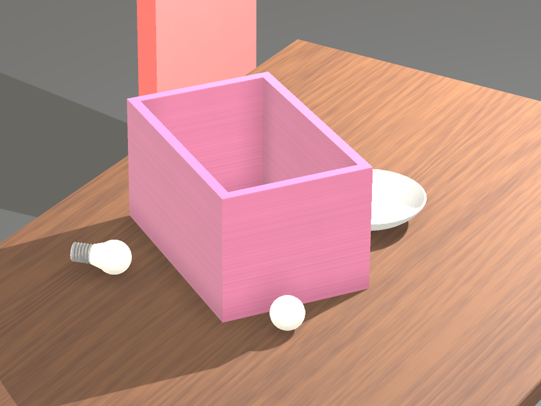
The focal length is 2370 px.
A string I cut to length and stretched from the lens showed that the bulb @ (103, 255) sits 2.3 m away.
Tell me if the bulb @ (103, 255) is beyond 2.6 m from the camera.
No.
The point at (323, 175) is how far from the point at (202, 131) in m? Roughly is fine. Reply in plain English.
Measured point to point, the point at (202, 131) and the point at (323, 175) are 0.2 m apart.
